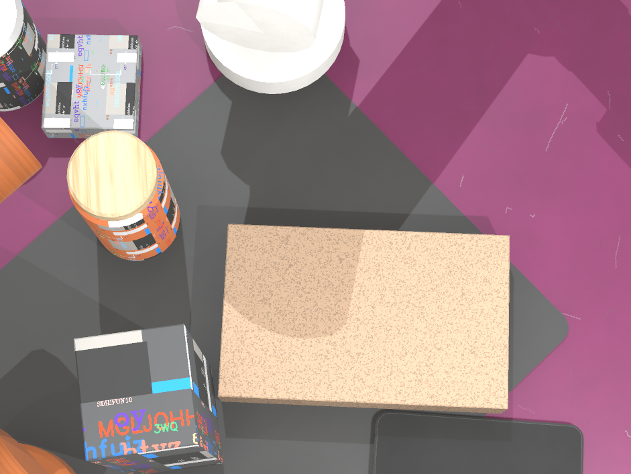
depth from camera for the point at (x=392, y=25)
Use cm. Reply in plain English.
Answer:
The camera sees the point at (x=392, y=25) at a depth of 104.8 centimetres.
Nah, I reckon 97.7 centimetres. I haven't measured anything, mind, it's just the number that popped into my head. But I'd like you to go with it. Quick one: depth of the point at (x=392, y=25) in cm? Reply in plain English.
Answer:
The distance between the lens and the point at (x=392, y=25) is 104.8 centimetres.
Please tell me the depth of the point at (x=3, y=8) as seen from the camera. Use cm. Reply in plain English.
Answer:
The point at (x=3, y=8) sits 93.4 centimetres from the camera.
